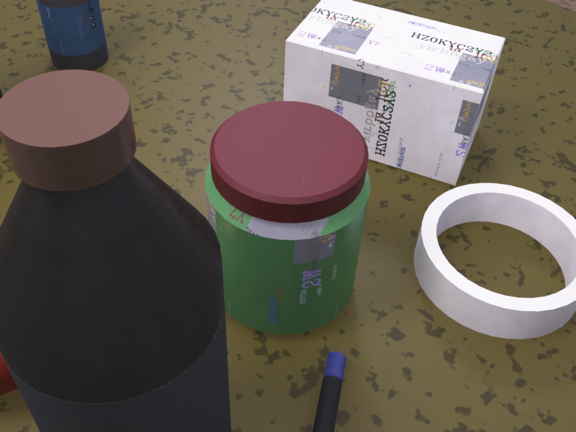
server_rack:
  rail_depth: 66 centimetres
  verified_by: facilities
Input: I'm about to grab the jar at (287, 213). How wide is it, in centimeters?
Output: It measures about 7.2 centimetres.
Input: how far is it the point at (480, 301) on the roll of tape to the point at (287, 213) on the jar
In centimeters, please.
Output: It's about 11.7 centimetres.
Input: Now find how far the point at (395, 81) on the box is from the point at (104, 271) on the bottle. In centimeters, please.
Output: The distance is about 26.2 centimetres.
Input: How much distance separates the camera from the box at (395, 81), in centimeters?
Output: Somewhere near 38.2 centimetres.
